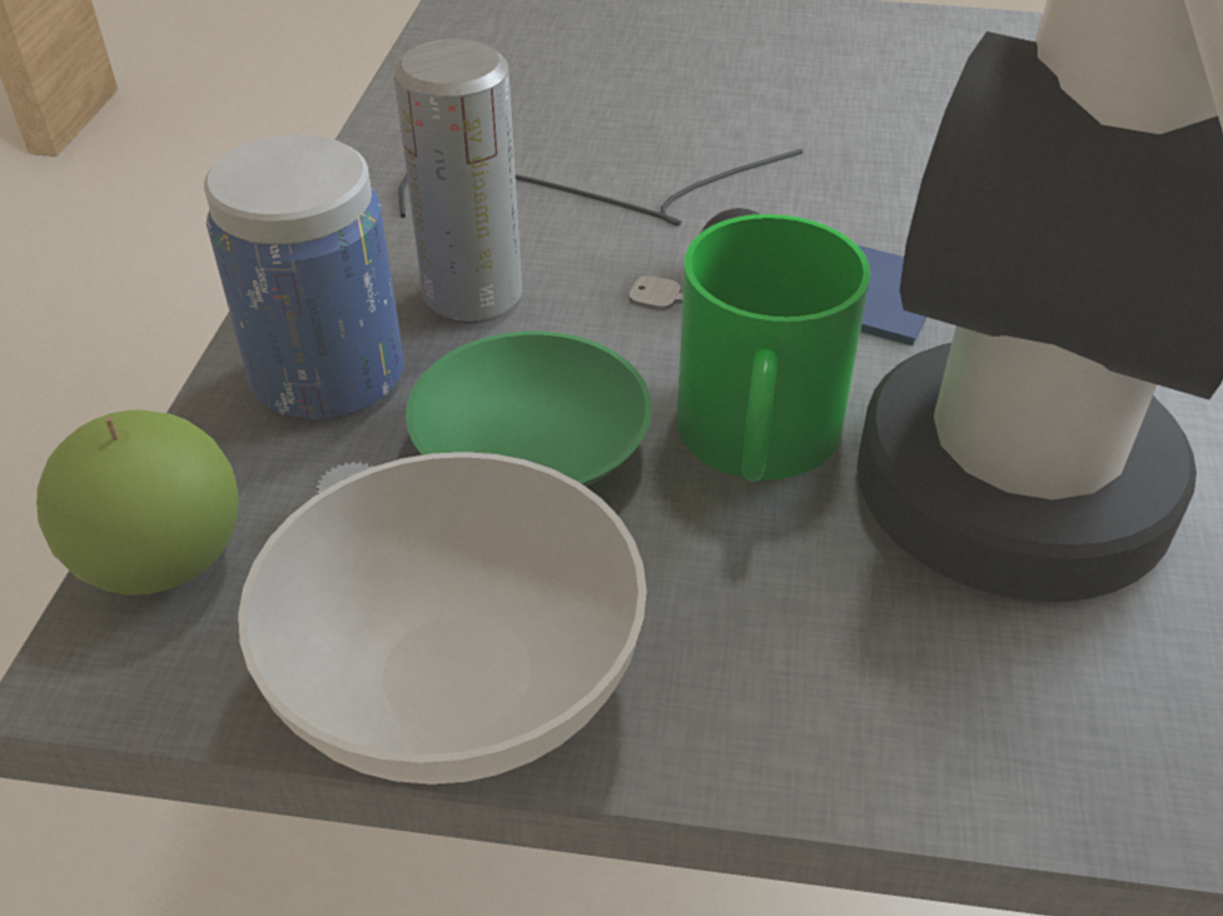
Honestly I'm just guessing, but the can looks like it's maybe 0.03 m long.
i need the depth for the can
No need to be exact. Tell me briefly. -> The camera is 0.59 m from the can.
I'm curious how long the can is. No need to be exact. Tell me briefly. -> Roughly 0.14 m.
